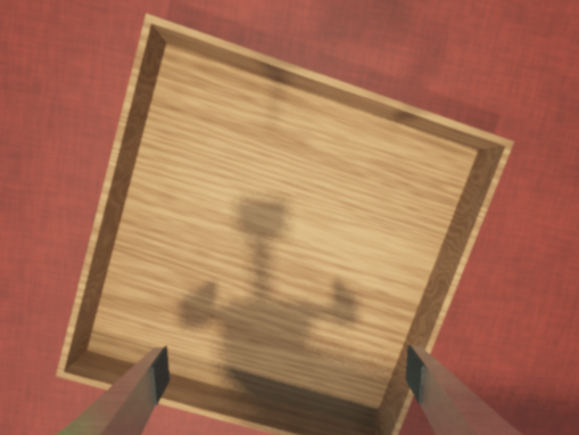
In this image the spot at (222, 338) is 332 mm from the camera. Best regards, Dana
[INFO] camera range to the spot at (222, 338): 332 mm.
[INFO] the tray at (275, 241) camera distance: 324 mm.
